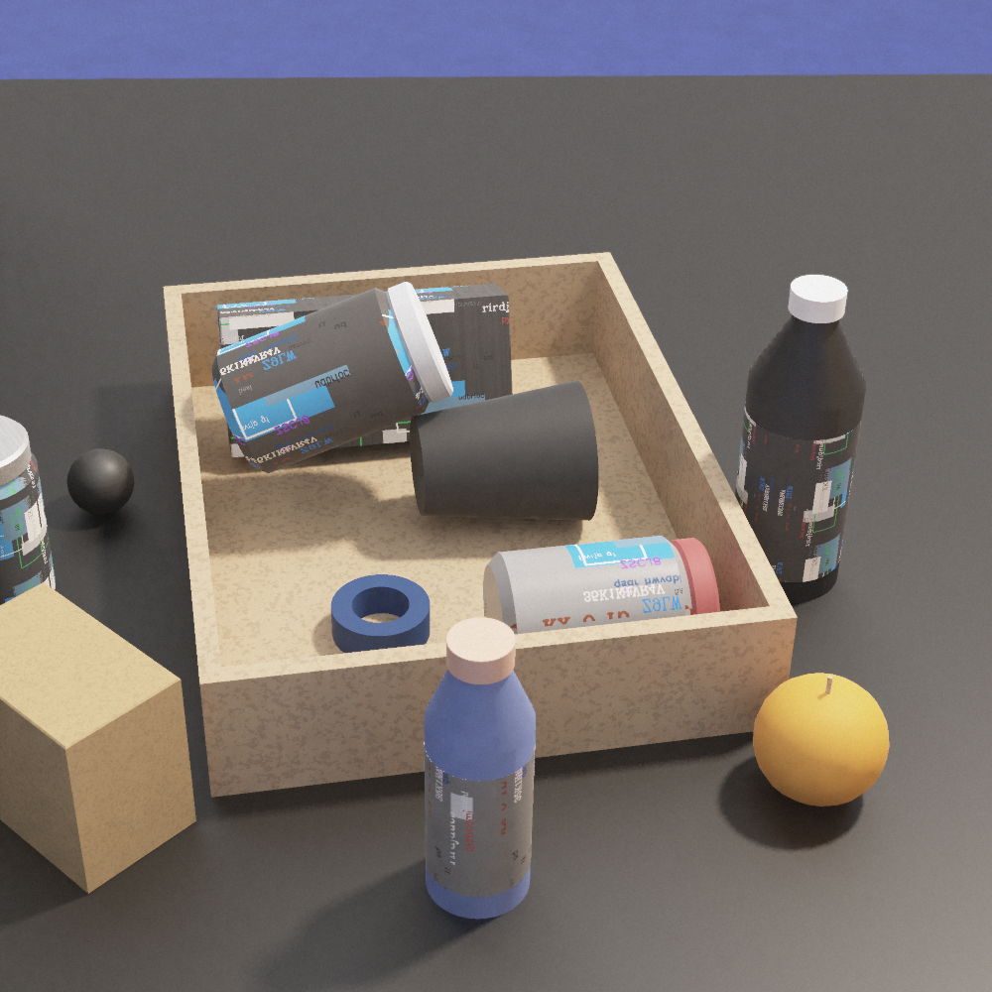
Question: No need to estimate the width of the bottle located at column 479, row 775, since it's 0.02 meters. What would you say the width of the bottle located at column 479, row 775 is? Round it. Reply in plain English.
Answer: 0.02 meters wide.

